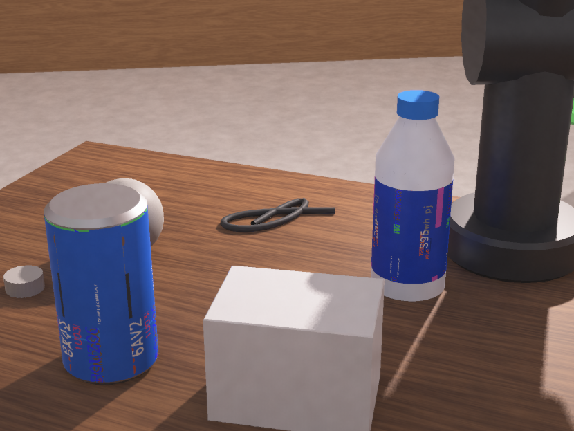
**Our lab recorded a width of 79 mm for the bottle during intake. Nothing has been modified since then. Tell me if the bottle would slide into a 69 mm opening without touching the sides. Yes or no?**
No

